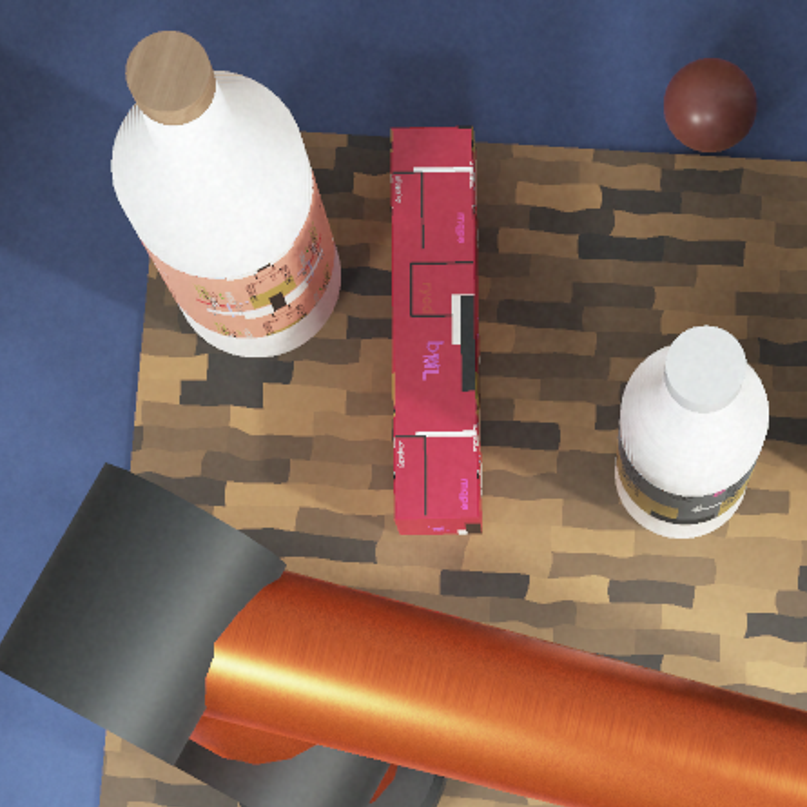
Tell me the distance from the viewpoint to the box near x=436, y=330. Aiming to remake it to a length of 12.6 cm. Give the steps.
Real span ≈ 18.1 cm
Opposite edges: (433, 127), (438, 533)
Apparent span = sqrt((438 - 433)^2 + (533 - 127)^2) = 406 px
Focal length ≈ 2840 px
Depth = focal length * real span / apparent span = 2840 * 18.1 / 406 = 126.6 cm
